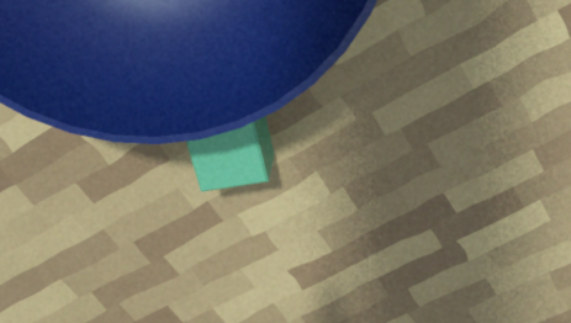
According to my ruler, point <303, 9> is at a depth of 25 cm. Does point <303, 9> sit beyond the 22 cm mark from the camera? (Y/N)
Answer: Y
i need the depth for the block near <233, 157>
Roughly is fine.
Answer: Roughly 28 cm
